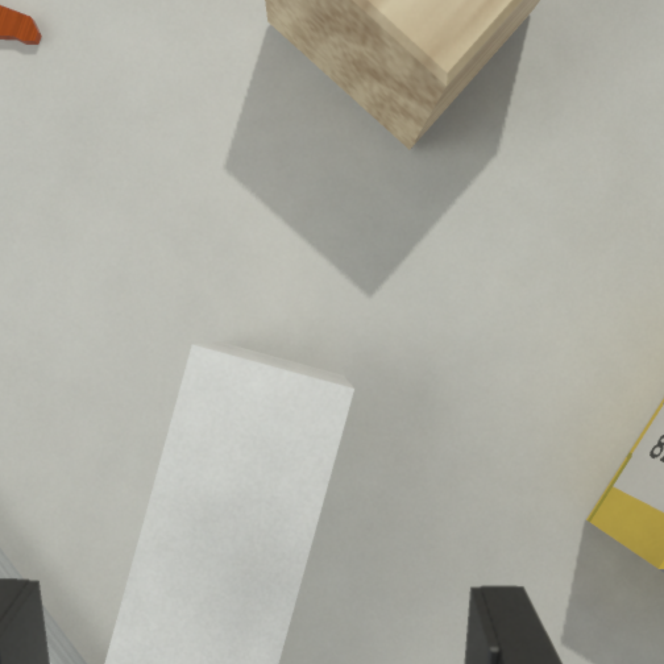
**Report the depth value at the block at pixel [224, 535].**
approx. 14.3 centimetres

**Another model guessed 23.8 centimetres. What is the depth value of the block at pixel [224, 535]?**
approx. 14.3 centimetres

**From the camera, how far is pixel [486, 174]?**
approx. 18.8 centimetres

